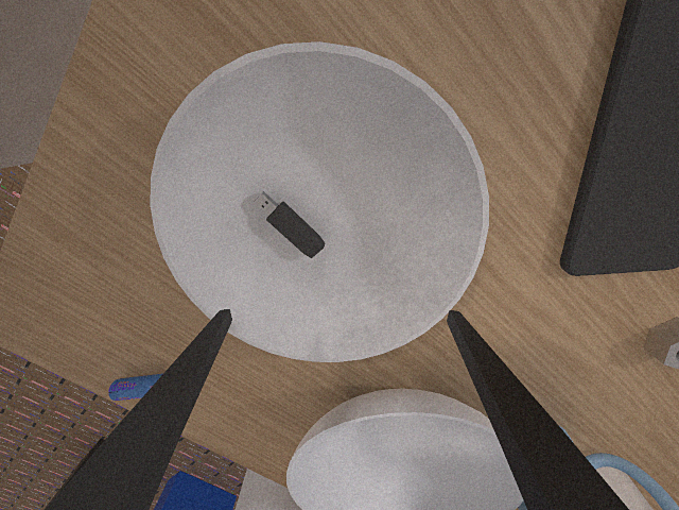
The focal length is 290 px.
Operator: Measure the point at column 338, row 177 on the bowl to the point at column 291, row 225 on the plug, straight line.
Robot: 4.1cm
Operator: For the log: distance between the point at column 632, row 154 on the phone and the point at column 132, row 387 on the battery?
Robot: 38.9cm
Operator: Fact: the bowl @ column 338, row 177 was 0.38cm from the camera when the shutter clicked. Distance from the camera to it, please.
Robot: About 17.4cm, going by the photo. Is 0.38cm a typo?
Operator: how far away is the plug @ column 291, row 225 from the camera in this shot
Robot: 17.8cm
